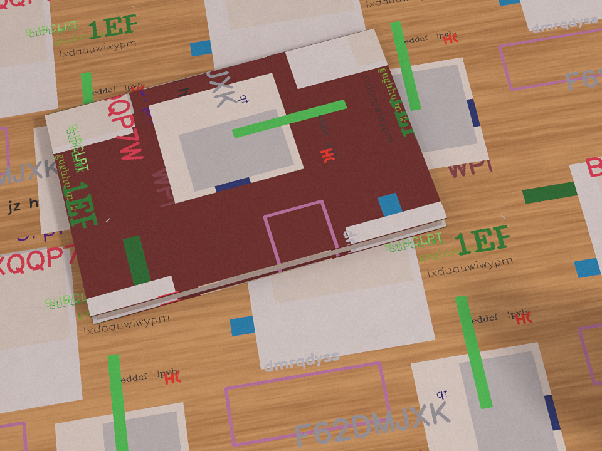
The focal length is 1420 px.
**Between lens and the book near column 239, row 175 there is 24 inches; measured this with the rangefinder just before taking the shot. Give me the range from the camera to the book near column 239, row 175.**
The camera is 24 inches from the book near column 239, row 175.

